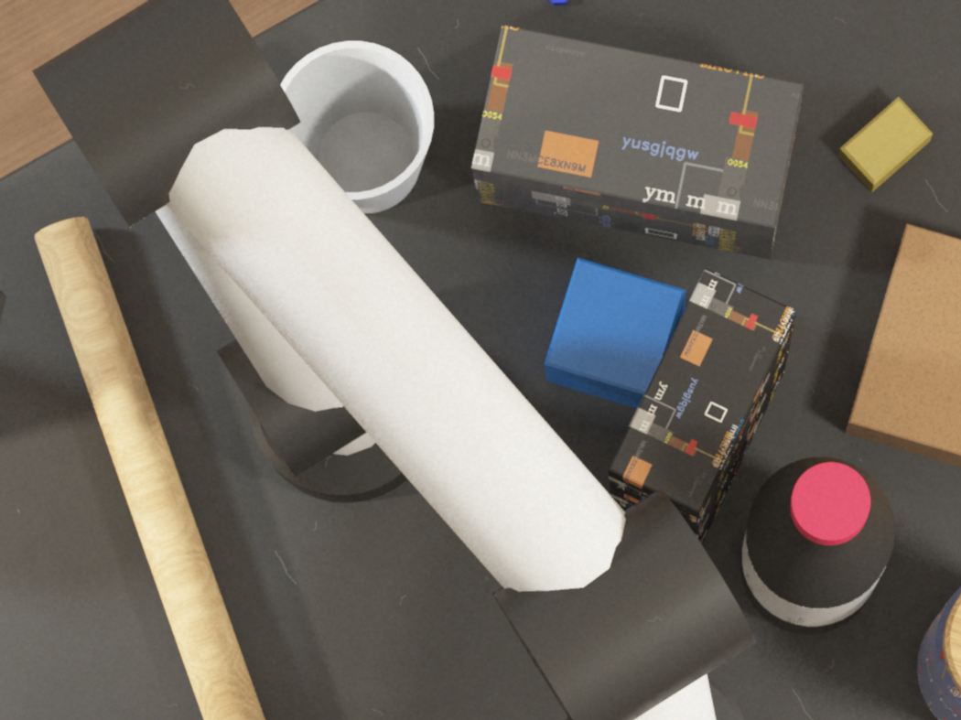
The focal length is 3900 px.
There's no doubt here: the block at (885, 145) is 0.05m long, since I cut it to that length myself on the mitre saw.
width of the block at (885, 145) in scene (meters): 0.03
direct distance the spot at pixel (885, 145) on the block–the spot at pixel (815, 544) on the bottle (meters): 0.37
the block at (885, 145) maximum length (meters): 0.05
